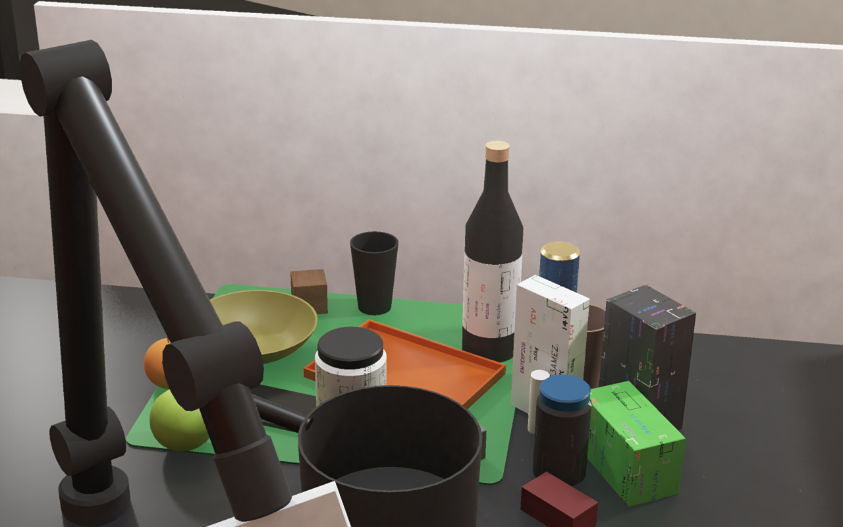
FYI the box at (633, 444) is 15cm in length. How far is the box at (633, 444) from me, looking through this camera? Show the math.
Real size = 15.0 cm (from the question)
Edge pixels: (590, 394), (675, 494)
Size in pixels = √((675 - 590)² + (494 - 394)²) = 131 px
Focal length ≈ 1330 px
Depth = focal length × real size / size in pixels = 1330 × 15.0 / 131 = 152.3 cm
